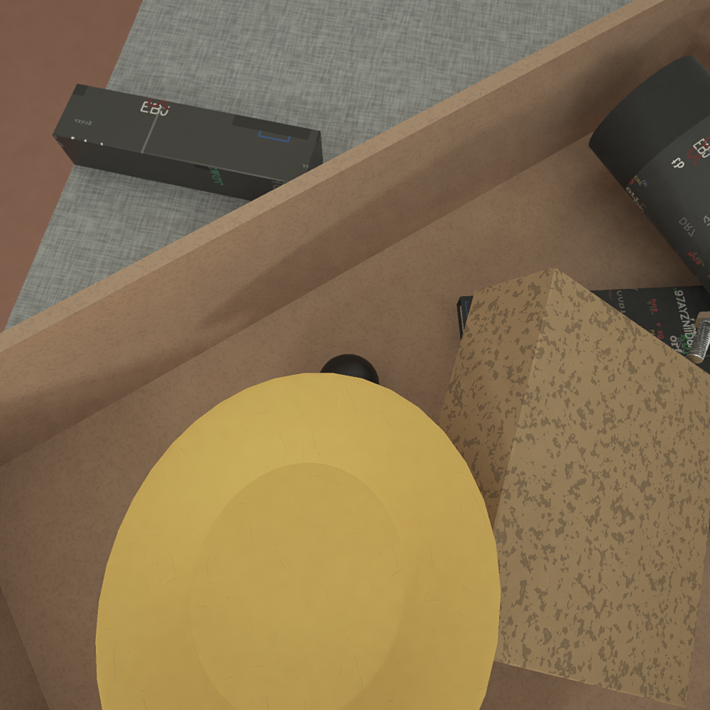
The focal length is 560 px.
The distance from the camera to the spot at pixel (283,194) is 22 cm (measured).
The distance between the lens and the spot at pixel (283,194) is 22 cm.
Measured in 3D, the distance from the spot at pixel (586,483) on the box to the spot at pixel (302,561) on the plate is 9.9 cm.
